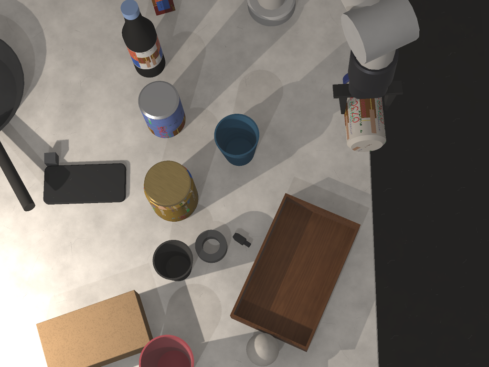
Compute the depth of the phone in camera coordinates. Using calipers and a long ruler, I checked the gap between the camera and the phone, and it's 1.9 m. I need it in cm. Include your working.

Distance = 190.0 cm (as stated)
So the depth is 190.0 cm.
